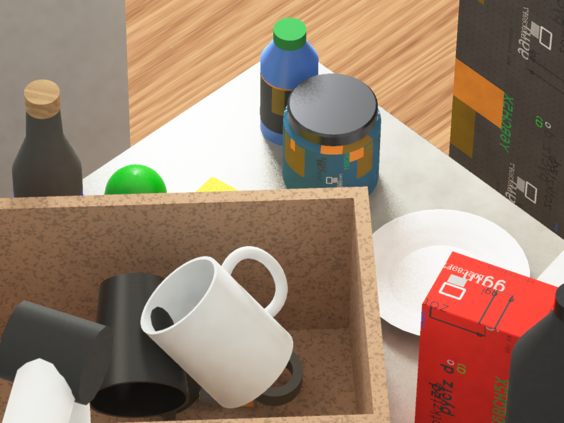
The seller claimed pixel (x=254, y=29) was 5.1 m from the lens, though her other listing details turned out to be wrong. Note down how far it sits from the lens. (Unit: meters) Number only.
4.1
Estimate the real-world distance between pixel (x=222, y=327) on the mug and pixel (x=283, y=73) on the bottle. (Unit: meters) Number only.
0.4
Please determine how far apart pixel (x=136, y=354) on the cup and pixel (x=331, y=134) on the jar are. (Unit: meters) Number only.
0.3
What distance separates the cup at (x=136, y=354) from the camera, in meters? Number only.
2.6
